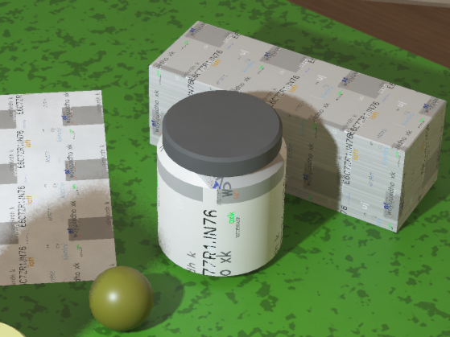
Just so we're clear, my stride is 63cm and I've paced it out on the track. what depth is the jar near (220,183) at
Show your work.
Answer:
Actual span ≈ 11.8 cm
Edge pixels: (221, 90), (221, 276)
Span in pixels = 276 − 90 = 186 px
Focal length ≈ 1650 px
Distance from the camera = focal length × actual span / span in pixels = 1650 × 11.8 / 186 = 104.7 cm
